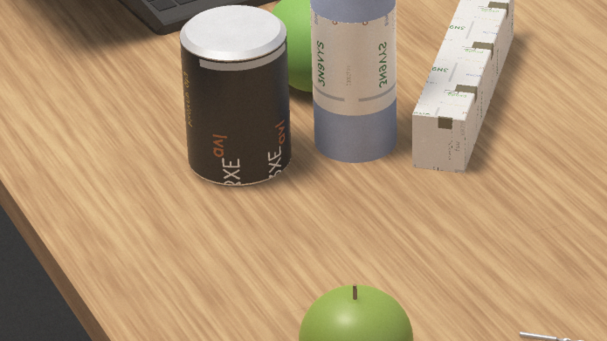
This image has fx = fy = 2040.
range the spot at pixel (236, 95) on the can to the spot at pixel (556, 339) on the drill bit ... 28 centimeters
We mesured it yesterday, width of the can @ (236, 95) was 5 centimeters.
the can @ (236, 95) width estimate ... 5 centimeters
